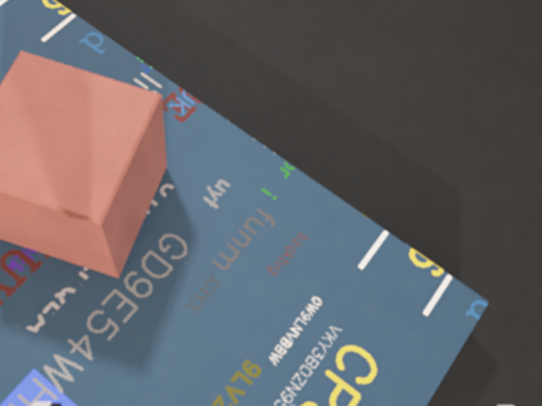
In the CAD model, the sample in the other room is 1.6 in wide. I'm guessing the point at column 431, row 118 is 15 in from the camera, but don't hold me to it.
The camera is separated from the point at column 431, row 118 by 11.8 in.
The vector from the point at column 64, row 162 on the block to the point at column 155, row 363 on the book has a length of 2.9 in.
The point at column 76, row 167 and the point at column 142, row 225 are 2 in apart.
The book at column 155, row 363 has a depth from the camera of 8.1 in.
